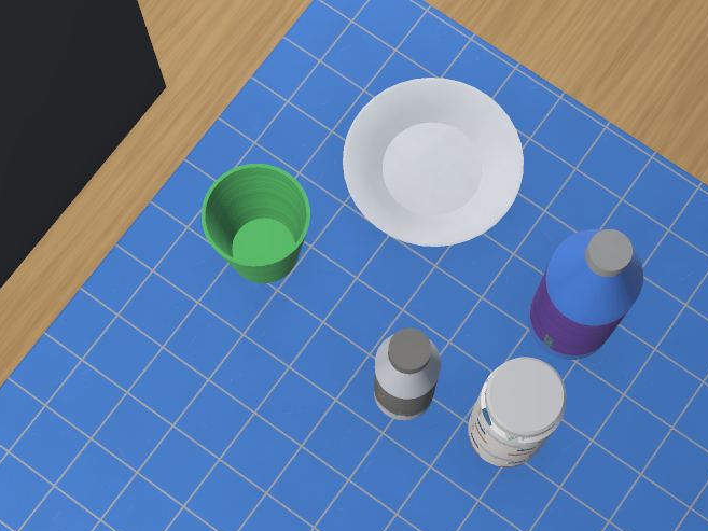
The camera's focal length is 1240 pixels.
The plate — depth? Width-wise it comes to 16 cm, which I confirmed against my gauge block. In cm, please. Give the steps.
Real span = 16.0 cm (as stated)
Edges: (343, 162), (523, 162)
Span in pixels = 523 - 343 = 180 px
Depth = focal length · real span / span in pixels = 1240 · 16.0 / 180 = 110.2 cm
